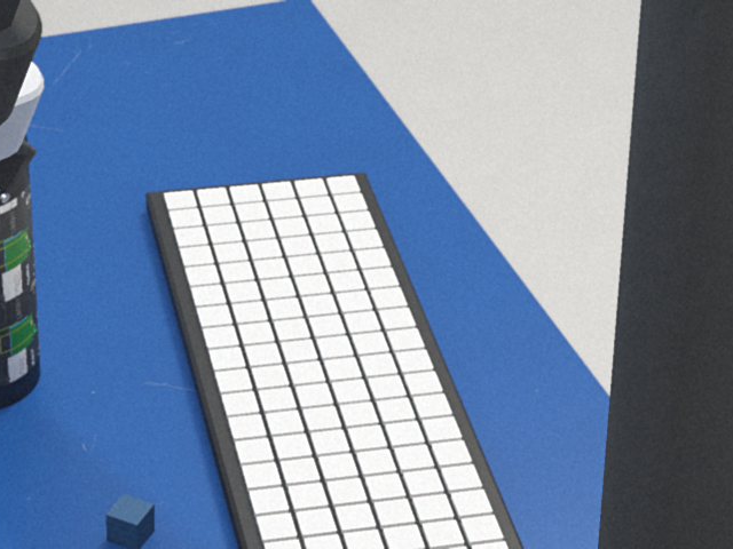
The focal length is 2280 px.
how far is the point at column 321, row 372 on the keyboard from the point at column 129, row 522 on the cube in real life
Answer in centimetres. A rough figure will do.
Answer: 15 cm
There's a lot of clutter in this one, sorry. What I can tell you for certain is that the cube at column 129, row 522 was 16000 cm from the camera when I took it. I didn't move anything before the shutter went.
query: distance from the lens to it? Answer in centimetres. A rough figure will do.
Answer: 16000 cm can't be right. It looks like about 107 cm.
